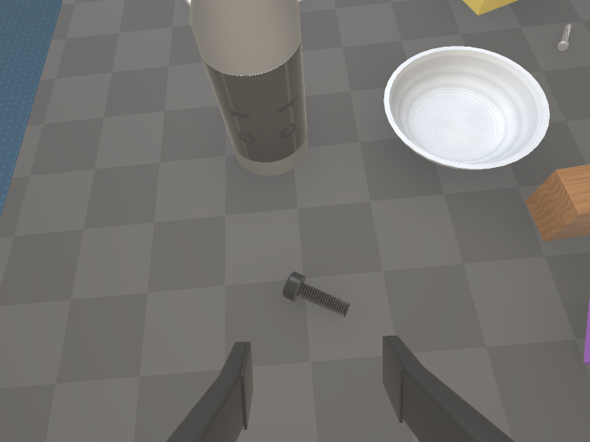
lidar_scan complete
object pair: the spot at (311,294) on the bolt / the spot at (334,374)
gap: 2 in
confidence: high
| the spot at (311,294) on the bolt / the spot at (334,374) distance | 2 in. |
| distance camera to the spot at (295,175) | 12 in. |
